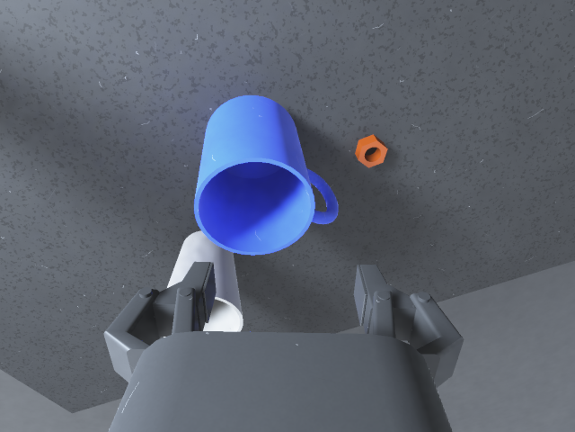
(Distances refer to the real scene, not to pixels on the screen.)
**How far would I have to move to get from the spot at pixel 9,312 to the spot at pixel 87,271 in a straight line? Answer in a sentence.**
As the crow flies, the spot at pixel 9,312 to the spot at pixel 87,271 is 127 mm.

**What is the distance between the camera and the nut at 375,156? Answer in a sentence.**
Measured from the camera, the nut at 375,156 is 383 mm away.

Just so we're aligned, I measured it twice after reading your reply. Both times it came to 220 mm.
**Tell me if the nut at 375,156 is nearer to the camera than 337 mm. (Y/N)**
Y.

